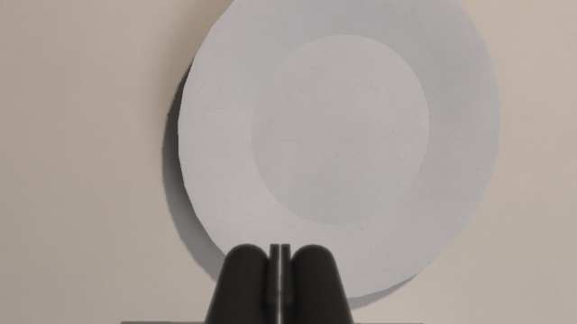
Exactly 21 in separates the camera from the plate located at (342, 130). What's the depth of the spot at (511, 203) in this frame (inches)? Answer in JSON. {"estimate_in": 24.3}
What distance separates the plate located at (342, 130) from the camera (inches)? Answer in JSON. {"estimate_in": 21}
